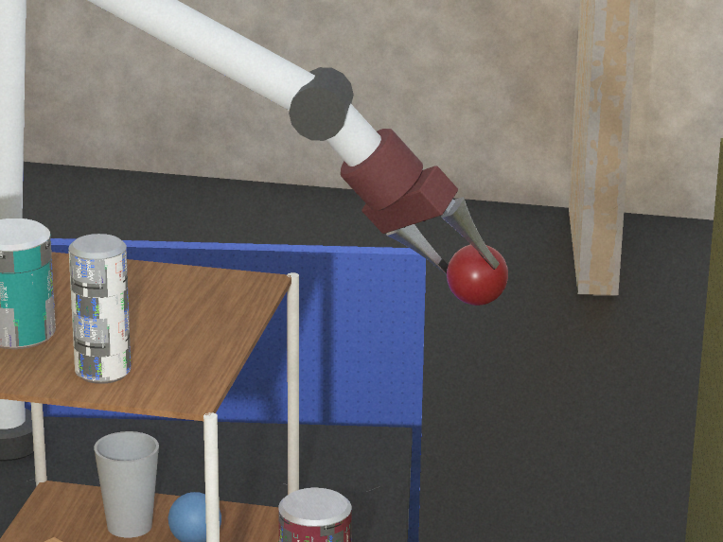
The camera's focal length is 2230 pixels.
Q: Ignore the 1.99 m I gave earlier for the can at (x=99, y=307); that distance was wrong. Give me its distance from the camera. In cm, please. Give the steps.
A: Actual size ≈ 5.2 cm
Opposite edges: (72, 309), (128, 307)
Apparent size = √((128 − 72)² + (309 − 307)²) = 56 px
Depth = focal length × actual size ÷ apparent size = 2230 × 5.2 ÷ 56 = 207.1 cm
